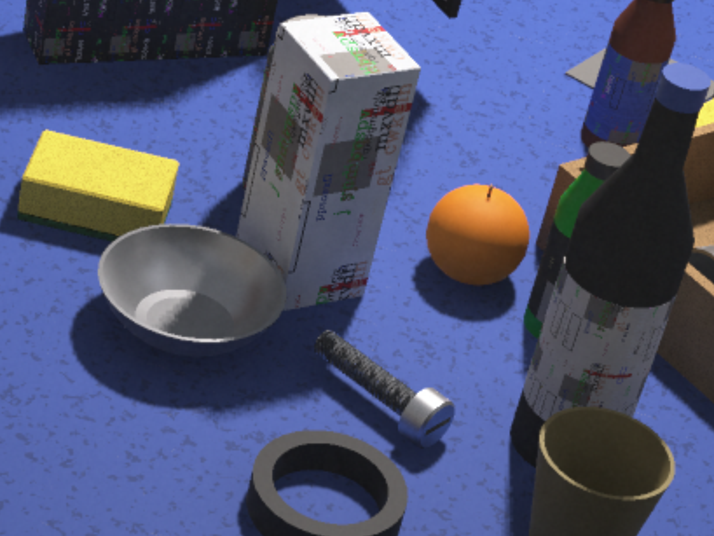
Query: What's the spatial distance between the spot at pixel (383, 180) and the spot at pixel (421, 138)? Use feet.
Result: The 3D distance between the spot at pixel (383, 180) and the spot at pixel (421, 138) comes to 0.8 ft.
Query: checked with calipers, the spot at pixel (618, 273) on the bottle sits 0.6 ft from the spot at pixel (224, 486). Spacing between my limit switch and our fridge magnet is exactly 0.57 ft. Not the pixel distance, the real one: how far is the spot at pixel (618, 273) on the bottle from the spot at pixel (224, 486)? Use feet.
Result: The vector from the spot at pixel (618, 273) on the bottle to the spot at pixel (224, 486) has a length of 0.6 ft.
